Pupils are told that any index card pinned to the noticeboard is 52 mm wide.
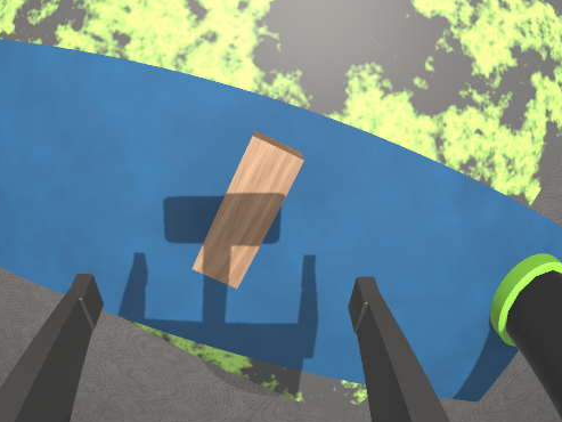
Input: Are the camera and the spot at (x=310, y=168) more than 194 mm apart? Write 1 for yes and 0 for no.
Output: 1
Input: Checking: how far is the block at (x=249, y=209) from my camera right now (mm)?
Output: 223
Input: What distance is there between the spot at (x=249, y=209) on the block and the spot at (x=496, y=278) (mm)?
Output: 223
